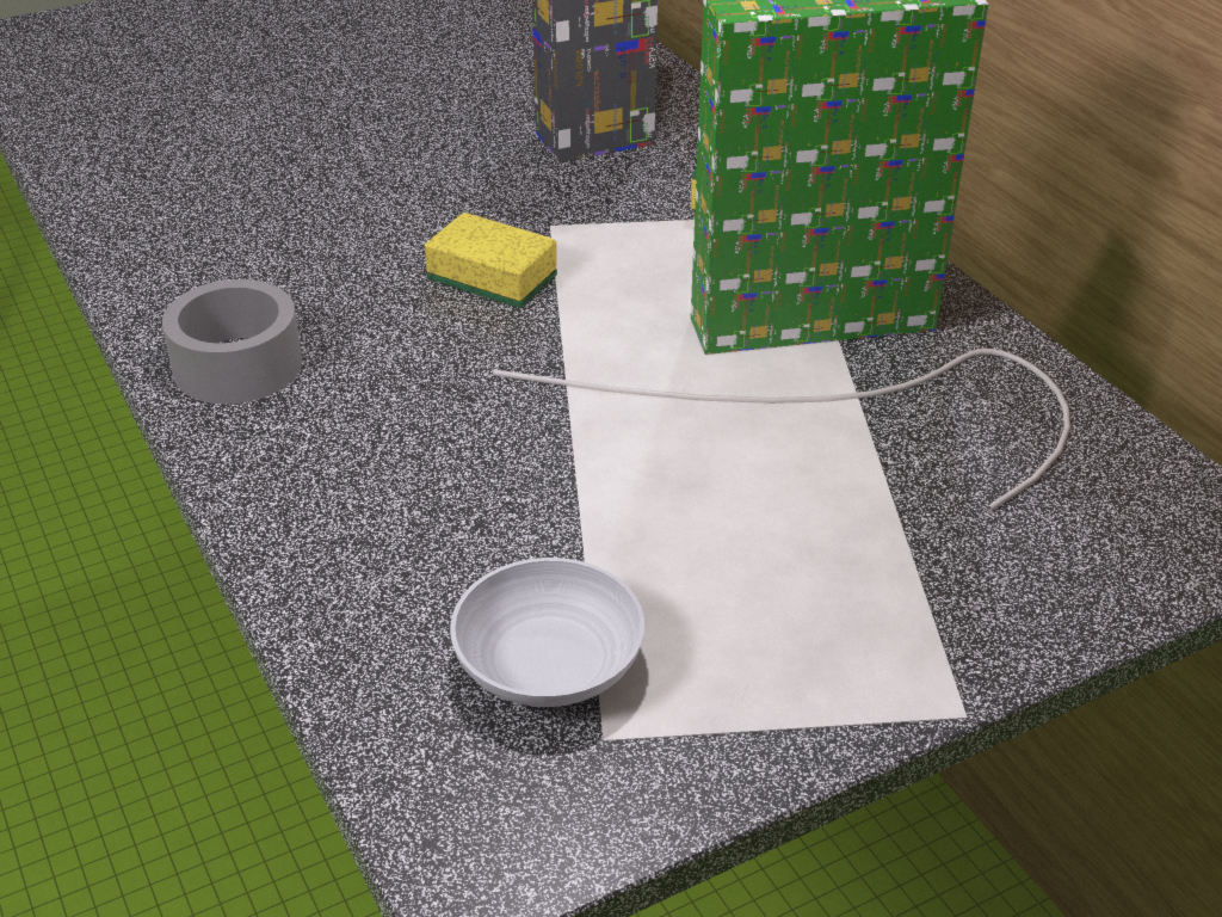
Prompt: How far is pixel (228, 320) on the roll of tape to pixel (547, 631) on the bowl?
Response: ~422 millimetres

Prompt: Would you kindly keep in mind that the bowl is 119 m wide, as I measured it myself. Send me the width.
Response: Roughly 119 millimetres. The 119 m figure must have the wrong number or unit.

